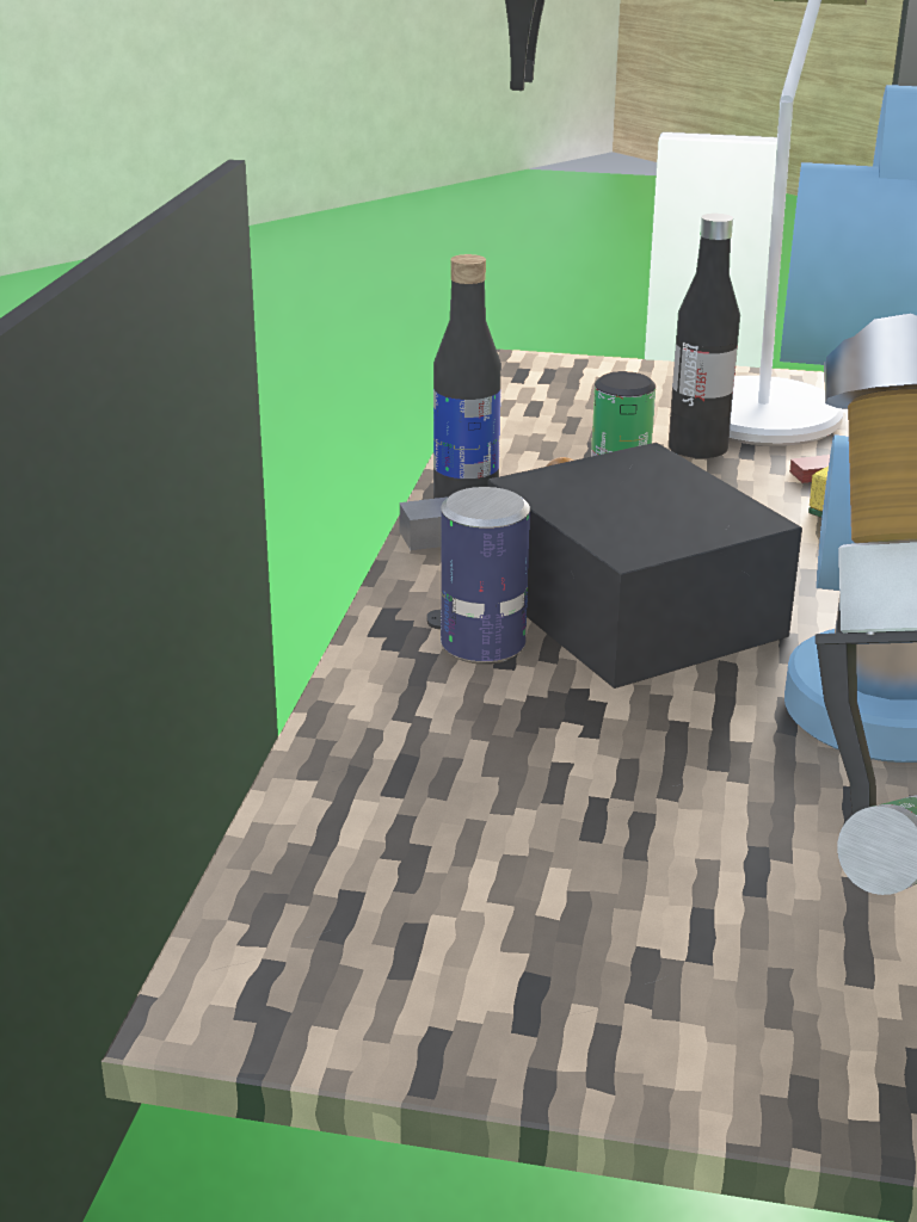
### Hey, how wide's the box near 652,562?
About 0.204 m

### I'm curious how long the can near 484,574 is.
About 0.134 m

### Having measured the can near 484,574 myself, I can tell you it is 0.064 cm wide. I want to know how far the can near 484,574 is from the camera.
About 1.169 m

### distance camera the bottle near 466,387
About 1.378 m

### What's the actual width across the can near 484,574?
That 0.064 cm doesn't fit this picture. I'd estimate 0.064 m.

